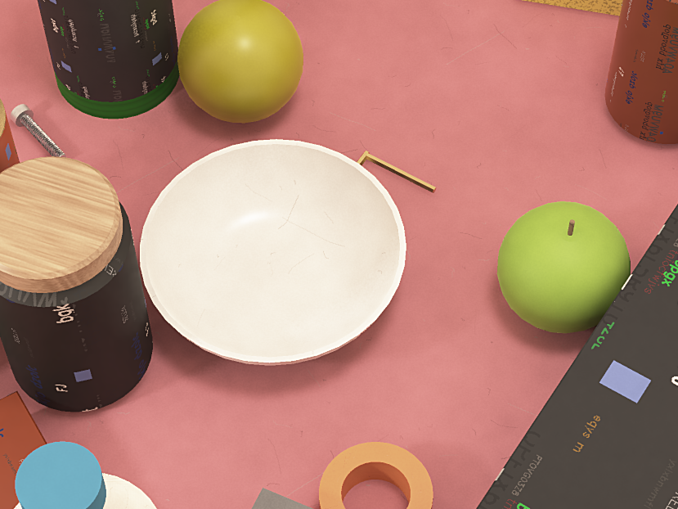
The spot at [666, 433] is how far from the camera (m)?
0.757 meters.

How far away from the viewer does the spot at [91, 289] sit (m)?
About 0.739 meters from the camera.

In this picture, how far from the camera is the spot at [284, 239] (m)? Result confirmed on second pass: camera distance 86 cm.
According to the information above, 0.86 meters.

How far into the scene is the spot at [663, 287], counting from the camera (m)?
Depth: 0.786 meters.

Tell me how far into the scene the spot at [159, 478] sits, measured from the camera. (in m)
That's 0.793 meters.

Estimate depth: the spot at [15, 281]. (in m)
0.716 meters from the camera.

